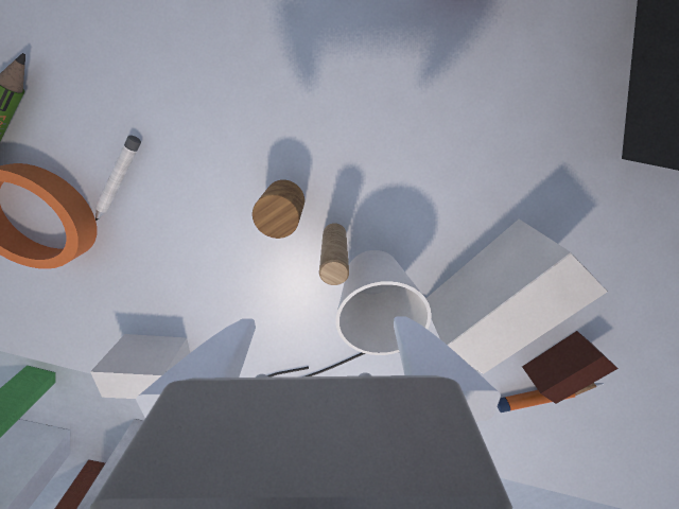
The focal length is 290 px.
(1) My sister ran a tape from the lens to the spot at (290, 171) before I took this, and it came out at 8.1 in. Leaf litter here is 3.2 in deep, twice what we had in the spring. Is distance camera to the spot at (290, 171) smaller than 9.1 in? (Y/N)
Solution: Y
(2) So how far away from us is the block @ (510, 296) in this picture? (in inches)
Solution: 7.5 in
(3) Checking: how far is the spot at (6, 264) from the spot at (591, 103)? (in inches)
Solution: 18.1 in
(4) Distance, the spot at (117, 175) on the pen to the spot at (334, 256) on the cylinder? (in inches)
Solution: 6.4 in
